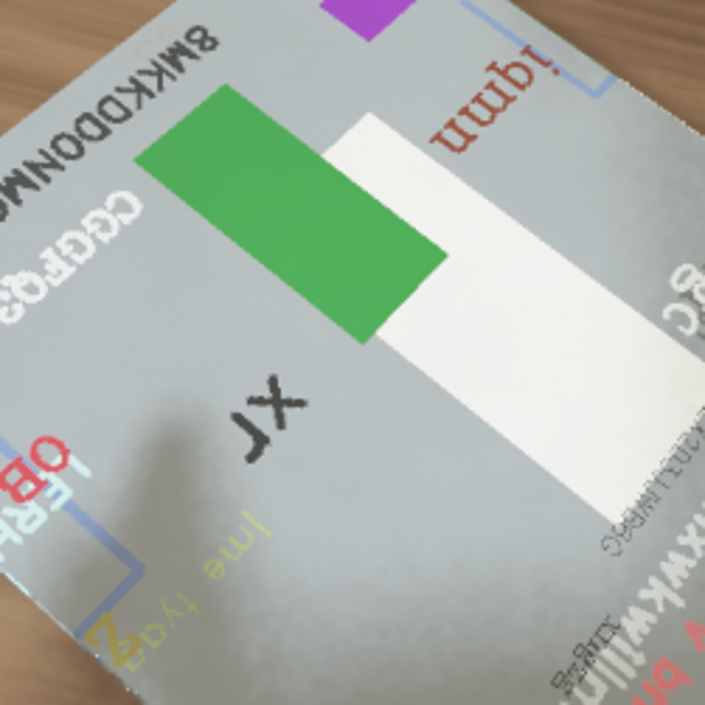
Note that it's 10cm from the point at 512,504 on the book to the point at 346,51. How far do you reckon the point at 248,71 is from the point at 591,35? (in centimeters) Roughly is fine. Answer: 9cm
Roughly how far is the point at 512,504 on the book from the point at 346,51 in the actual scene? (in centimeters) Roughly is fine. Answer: 10cm
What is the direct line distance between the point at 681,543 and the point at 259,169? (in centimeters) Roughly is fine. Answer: 10cm
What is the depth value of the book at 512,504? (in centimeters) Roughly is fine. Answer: 20cm
